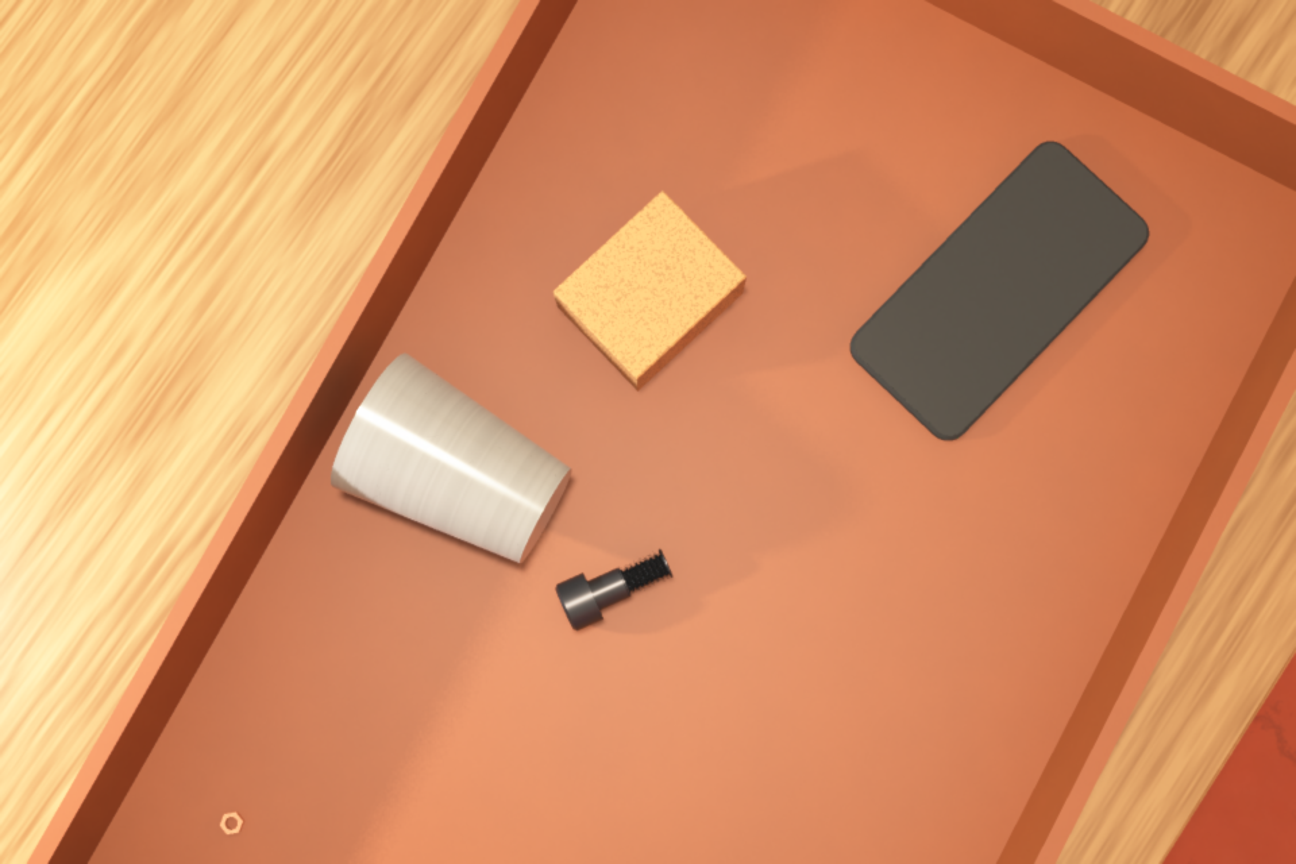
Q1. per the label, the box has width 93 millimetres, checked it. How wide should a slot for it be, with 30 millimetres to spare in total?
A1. 123 millimetres

